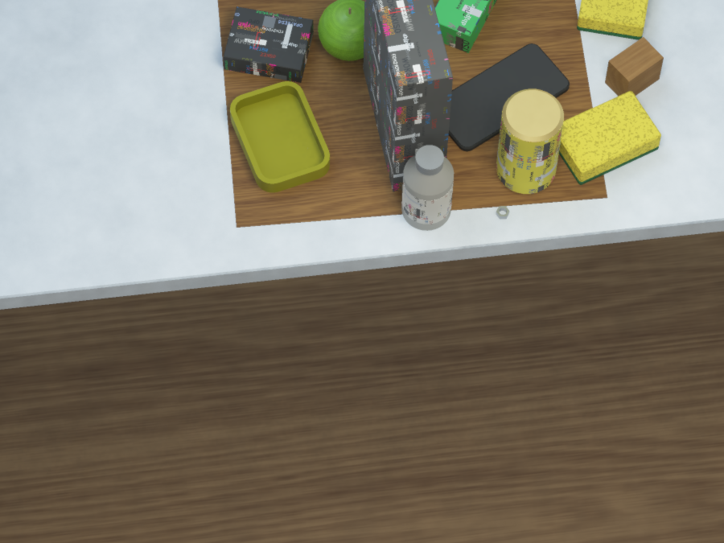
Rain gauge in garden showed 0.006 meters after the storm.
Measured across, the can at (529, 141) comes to 0.06 meters.
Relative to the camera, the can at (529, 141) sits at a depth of 2.73 meters.
